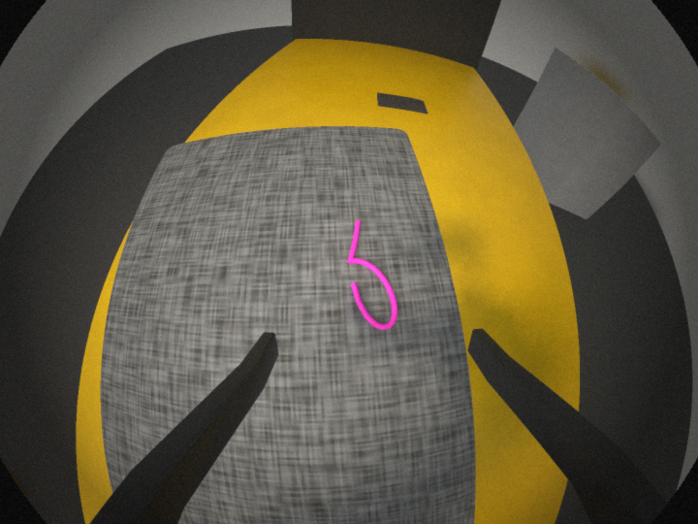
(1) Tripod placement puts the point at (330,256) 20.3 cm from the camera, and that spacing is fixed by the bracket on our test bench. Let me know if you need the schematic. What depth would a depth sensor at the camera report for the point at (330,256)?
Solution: 20.3 cm.
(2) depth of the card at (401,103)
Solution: ~32.5 cm.
